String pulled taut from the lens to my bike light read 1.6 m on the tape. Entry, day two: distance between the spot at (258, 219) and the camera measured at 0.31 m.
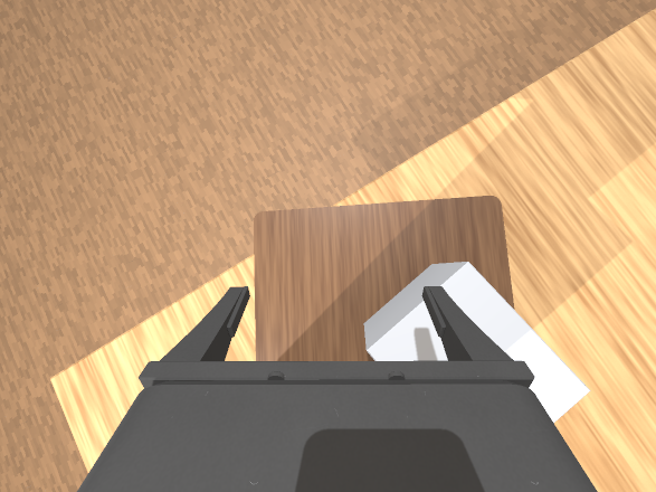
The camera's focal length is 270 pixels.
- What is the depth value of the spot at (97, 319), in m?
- 1.286 m
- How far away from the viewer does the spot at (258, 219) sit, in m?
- 0.31 m
